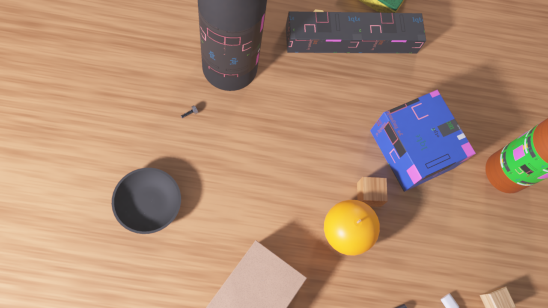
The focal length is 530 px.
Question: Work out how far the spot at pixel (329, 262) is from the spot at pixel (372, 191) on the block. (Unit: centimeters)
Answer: Approx. 10.3 centimetres

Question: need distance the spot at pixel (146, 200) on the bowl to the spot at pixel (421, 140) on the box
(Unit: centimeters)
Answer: Approx. 34.5 centimetres

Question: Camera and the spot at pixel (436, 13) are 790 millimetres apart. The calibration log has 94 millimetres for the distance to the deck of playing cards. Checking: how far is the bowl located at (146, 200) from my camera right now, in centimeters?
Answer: Approx. 65.5 centimetres

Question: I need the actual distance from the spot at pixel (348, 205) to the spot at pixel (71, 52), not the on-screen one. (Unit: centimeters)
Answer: Approx. 42.2 centimetres

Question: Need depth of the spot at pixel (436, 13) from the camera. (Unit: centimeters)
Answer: 79 centimetres

